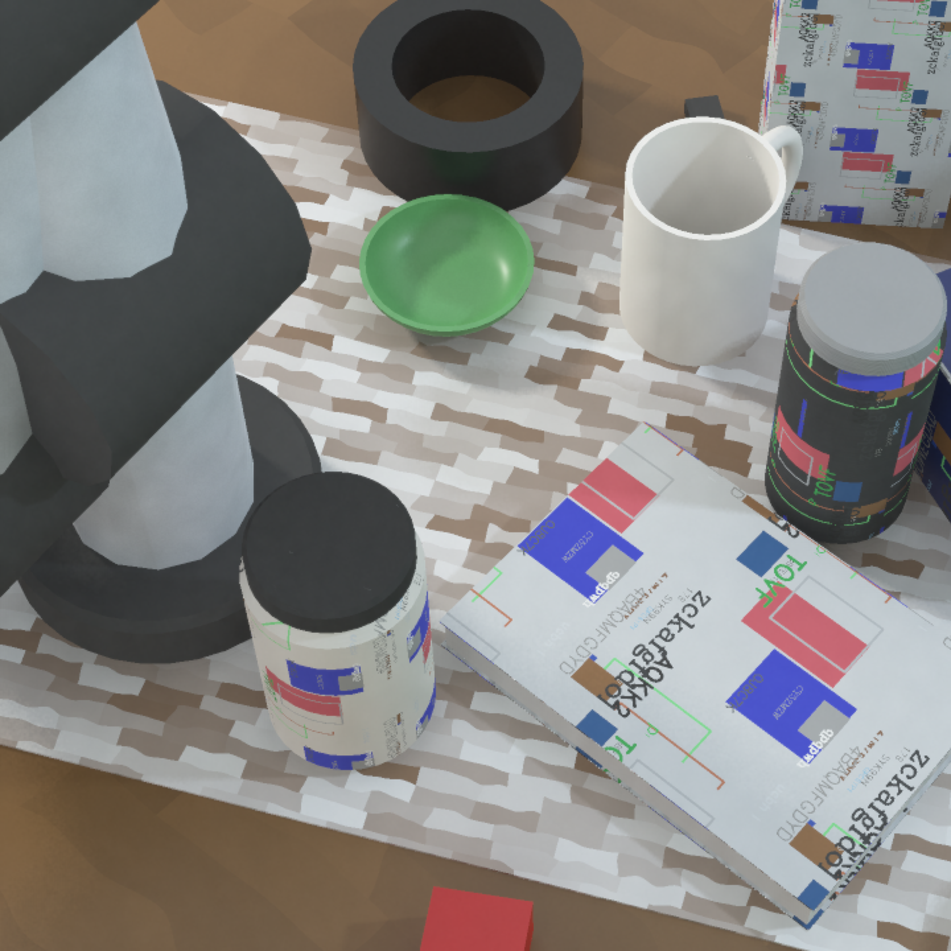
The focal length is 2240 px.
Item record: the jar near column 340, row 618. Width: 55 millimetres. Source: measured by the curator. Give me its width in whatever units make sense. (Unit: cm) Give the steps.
True span ≈ 5.5 cm (as stated)
So the width is 5.5 cm.
